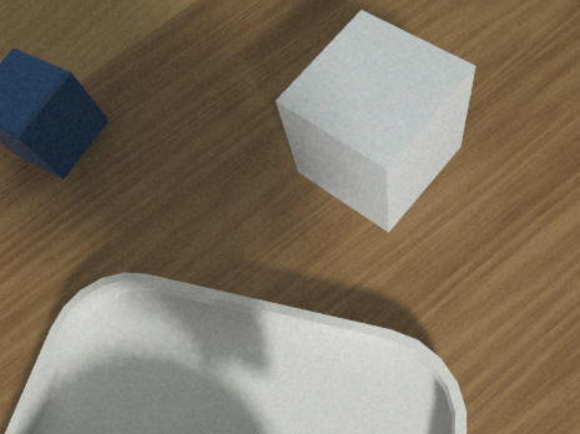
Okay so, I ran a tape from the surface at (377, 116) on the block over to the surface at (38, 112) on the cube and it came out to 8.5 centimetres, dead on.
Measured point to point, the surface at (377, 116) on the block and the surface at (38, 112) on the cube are 8.5 centimetres apart.
